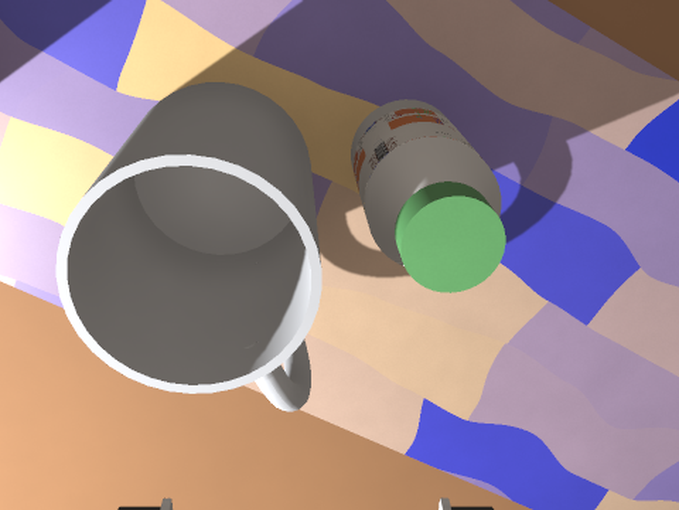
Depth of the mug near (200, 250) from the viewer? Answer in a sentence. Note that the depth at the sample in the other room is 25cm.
In camera coordinates, the mug near (200, 250) has a depth of 30.4cm.
